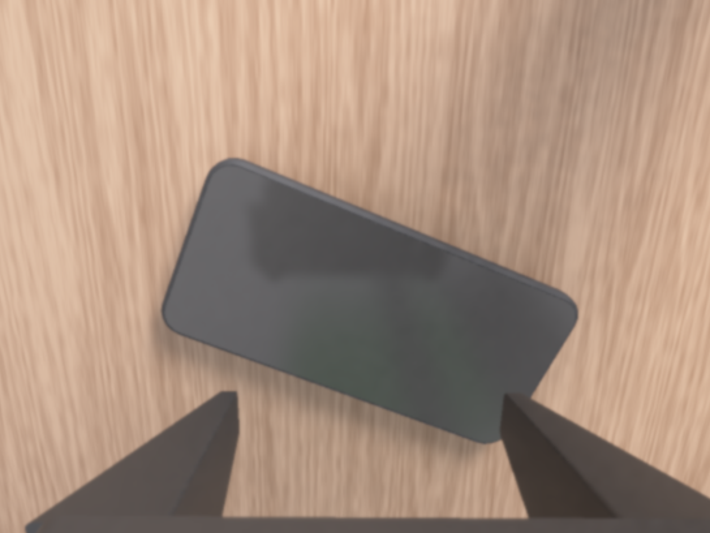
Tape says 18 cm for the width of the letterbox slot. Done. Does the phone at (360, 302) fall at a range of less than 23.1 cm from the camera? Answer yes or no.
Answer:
Yes.
